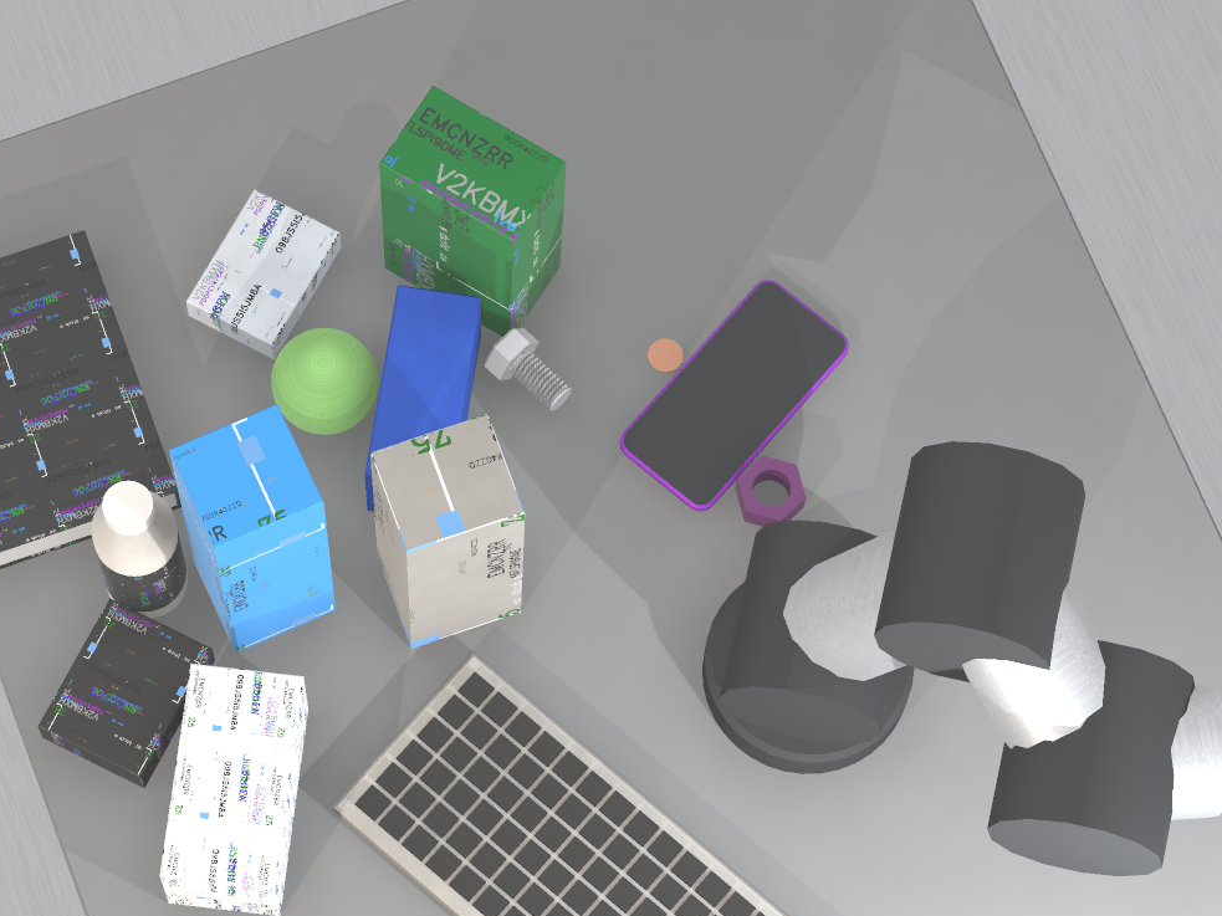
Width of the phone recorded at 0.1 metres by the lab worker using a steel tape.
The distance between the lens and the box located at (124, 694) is 3.28 metres.
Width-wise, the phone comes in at 0.1 metres.
